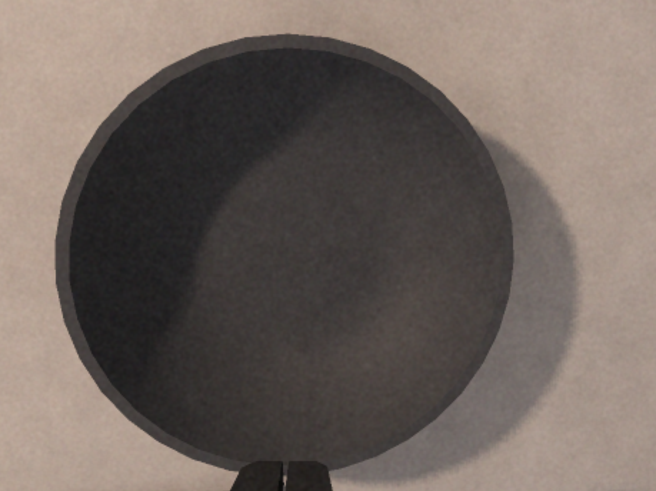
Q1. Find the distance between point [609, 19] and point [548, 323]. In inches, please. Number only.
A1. 3.6

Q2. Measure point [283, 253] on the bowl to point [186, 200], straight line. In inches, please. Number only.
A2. 1.2

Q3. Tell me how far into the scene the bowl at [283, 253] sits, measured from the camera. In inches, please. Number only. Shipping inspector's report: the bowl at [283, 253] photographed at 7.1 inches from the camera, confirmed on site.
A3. 7.1

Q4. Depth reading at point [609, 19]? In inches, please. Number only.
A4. 7

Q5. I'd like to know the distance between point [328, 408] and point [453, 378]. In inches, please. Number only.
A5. 1.4

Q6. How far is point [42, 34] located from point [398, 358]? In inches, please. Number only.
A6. 4.9

